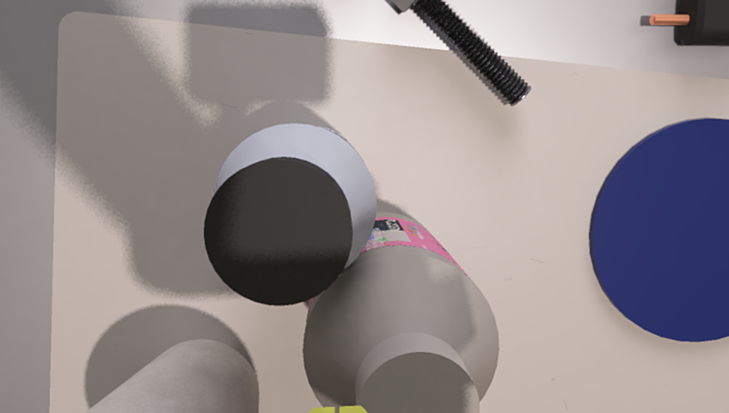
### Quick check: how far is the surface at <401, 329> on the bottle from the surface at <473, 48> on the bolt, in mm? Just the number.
135

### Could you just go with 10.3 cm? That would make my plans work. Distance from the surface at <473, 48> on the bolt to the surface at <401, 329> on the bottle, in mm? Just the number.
135

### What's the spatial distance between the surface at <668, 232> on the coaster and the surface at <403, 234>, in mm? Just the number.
137

